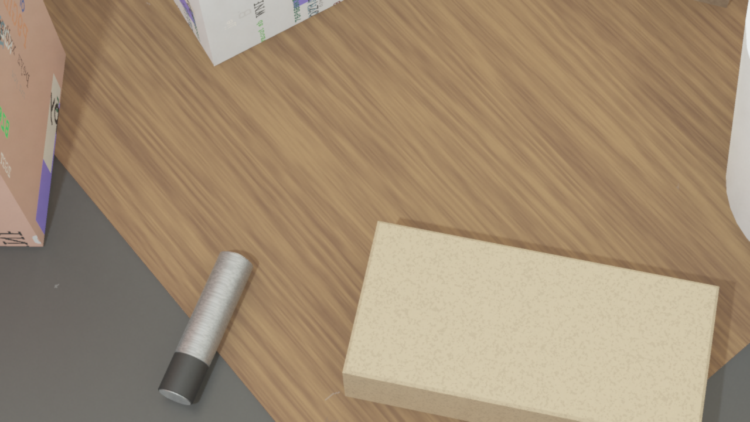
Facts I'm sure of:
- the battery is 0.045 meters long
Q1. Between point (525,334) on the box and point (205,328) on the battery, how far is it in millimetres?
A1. 88 mm.

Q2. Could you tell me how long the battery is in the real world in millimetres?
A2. 45 mm.

